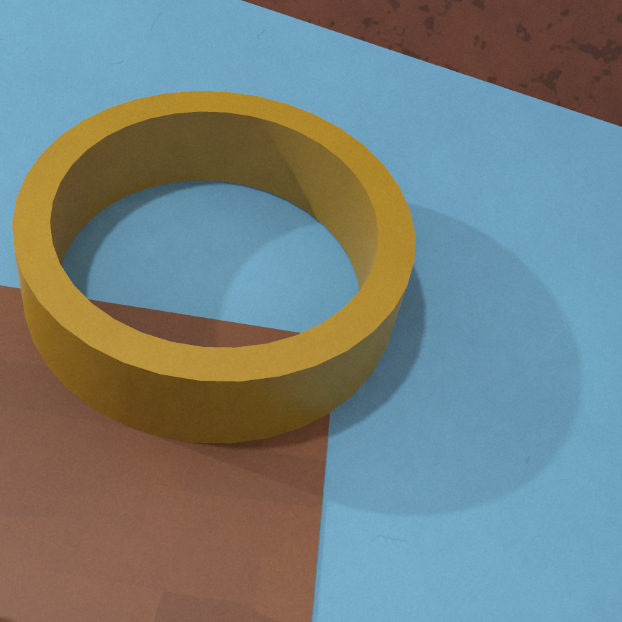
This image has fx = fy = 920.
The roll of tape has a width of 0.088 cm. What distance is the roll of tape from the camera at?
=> That's 0.248 meters.
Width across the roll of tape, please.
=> About 0.088 meters, going by the photo. Is 0.088 cm a typo?
